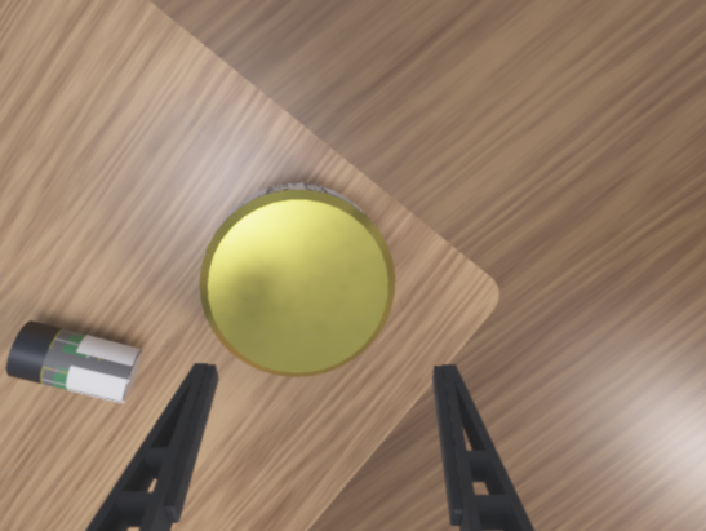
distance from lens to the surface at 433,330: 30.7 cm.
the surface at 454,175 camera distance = 28.8 cm
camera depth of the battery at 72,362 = 25.9 cm
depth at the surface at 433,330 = 30.7 cm
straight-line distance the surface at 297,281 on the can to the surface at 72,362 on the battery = 11.2 cm
